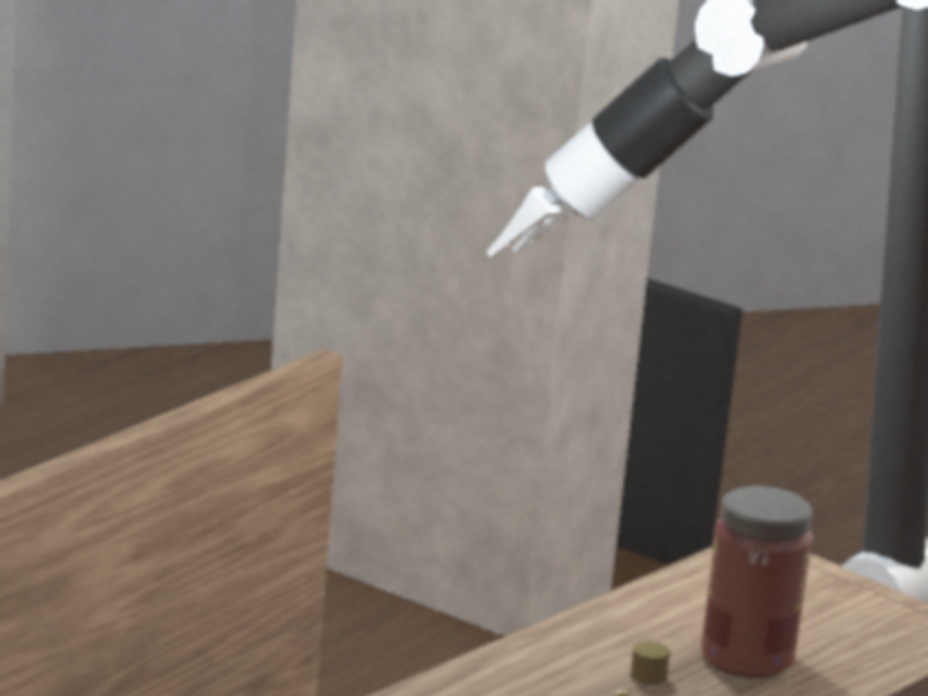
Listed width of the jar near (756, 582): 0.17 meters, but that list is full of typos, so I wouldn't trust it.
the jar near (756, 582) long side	0.12 meters
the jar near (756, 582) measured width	0.06 meters
